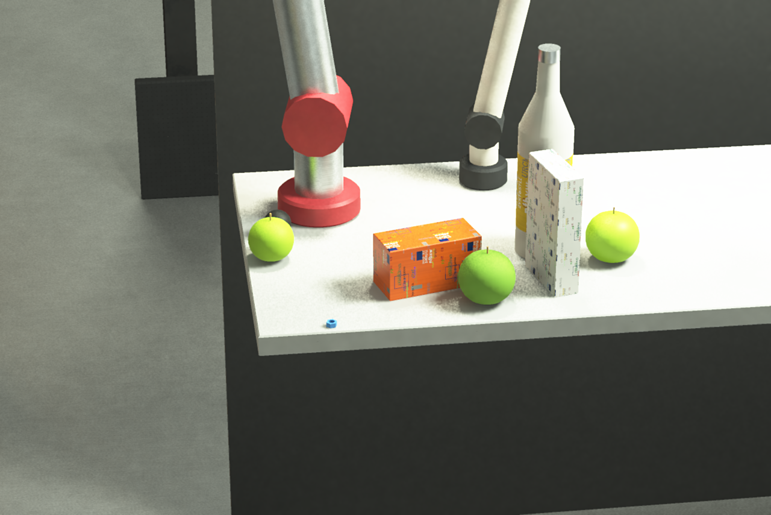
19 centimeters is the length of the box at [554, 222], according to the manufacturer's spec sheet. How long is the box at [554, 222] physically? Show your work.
True size = 19.0 cm (from the question)
So the length is 19.0 cm.
